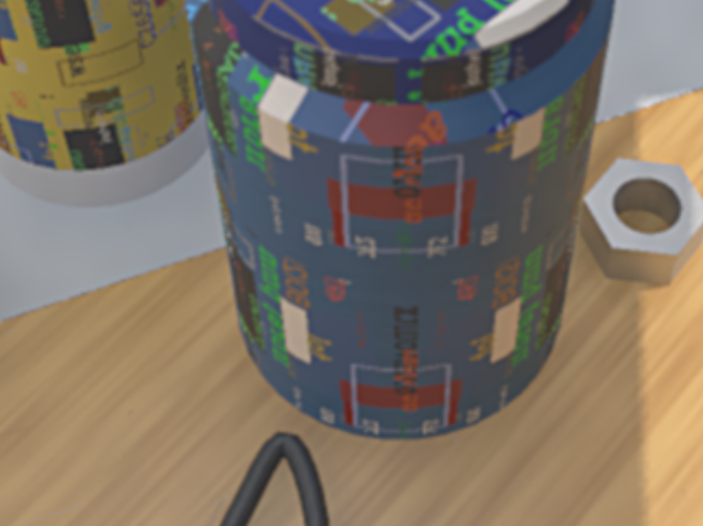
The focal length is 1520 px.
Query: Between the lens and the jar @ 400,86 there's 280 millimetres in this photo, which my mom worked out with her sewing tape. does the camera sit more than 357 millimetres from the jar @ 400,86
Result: no
